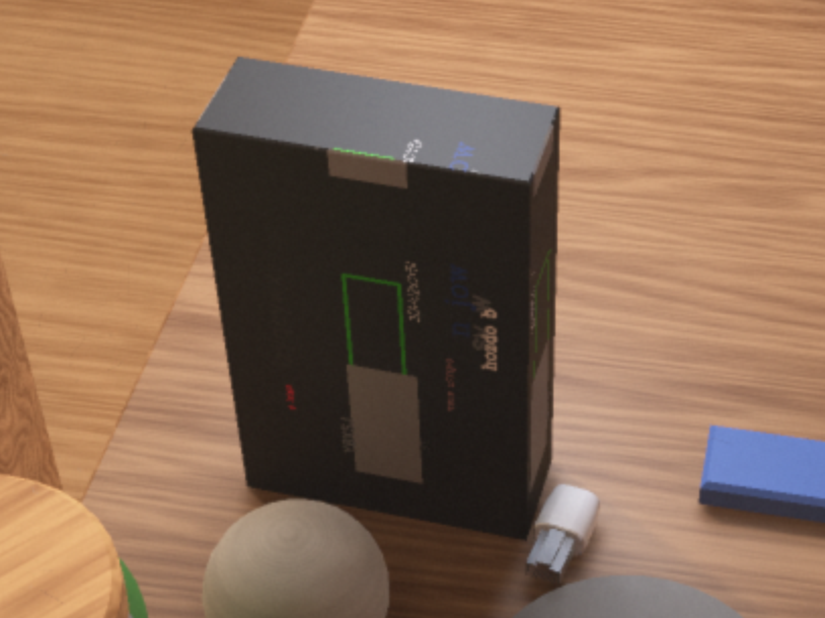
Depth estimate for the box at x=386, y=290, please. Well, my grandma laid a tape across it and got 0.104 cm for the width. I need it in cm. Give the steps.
0.104 cm can't be right, so I'll go by the picture.
True size ≈ 10.4 cm
Endpoints: (217, 294), (554, 303)
Size in the image = √((554 - 217)² + (303 - 294)²) = 337 px
Focal length ≈ 1770 px
Depth = focal length · true size / size in the image = 1770 · 10.4 / 337 = 54.6 cm
